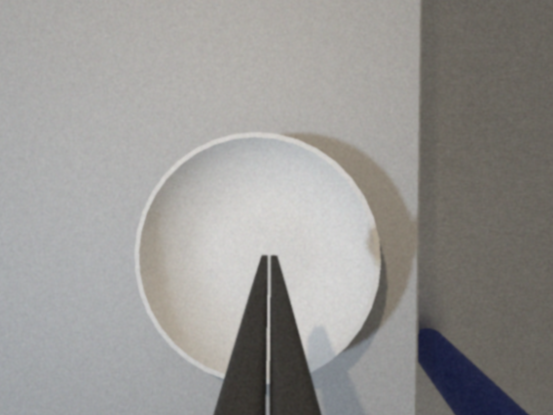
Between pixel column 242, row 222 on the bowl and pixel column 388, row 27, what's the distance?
0.173 m
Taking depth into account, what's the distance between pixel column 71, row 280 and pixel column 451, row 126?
0.86 m
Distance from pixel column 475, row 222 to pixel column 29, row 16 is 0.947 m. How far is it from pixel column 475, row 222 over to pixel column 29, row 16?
0.947 m
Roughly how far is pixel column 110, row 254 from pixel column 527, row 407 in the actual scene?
1.054 m
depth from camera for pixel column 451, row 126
0.844 m
